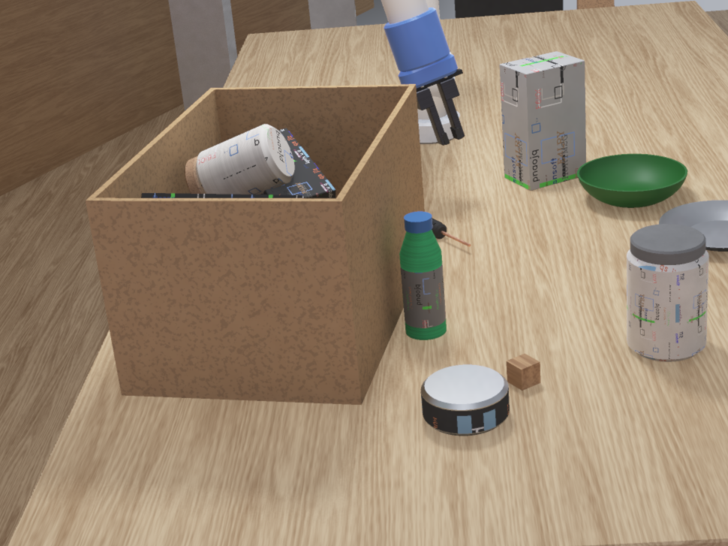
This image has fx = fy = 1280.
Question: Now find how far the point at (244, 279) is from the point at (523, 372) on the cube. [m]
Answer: 0.29

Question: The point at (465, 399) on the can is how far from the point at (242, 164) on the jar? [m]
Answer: 0.39

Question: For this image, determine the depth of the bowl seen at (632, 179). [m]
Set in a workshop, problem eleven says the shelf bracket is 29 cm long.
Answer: 1.77

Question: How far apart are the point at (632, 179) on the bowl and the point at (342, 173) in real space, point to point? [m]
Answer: 0.43

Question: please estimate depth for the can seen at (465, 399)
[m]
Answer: 1.21

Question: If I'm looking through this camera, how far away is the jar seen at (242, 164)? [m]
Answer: 1.42

